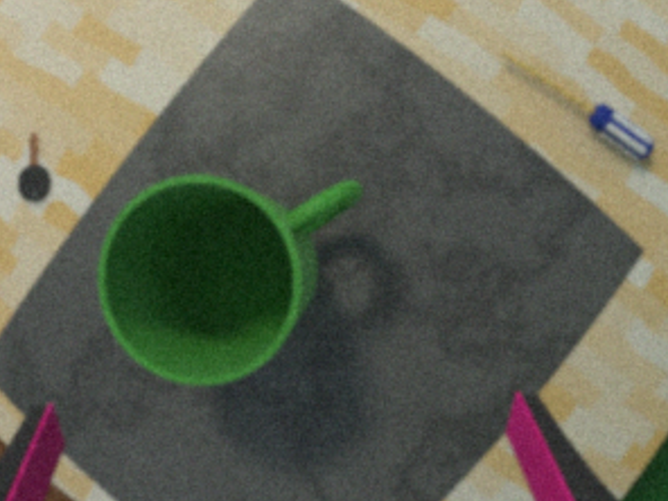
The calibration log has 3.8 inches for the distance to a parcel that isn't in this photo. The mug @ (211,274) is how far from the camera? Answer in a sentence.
In camera coordinates, the mug @ (211,274) has a depth of 13.5 inches.

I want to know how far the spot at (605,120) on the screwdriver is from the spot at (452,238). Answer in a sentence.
The segment joining the spot at (605,120) on the screwdriver and the spot at (452,238) has a length of 4.6 inches.

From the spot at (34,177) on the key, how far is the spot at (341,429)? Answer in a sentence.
A string stretched from the spot at (34,177) on the key to the spot at (341,429) would measure 9.9 inches.

